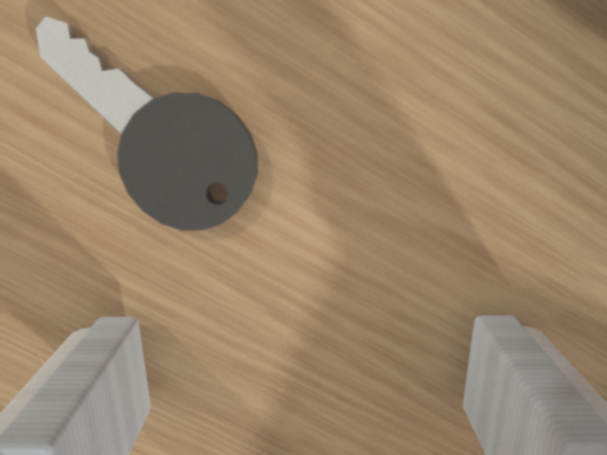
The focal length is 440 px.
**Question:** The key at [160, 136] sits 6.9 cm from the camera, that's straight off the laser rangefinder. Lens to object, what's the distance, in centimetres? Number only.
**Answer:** 6.9

